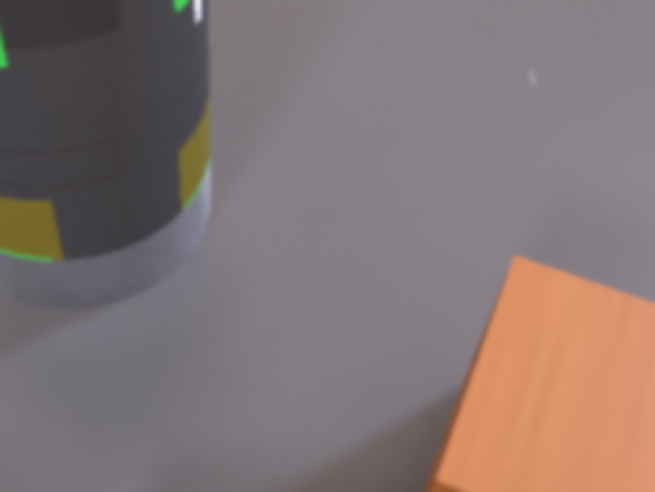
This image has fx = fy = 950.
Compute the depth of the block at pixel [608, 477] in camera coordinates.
118 millimetres
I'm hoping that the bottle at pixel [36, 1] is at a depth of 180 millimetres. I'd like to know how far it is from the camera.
115 millimetres
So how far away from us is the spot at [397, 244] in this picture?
185 millimetres
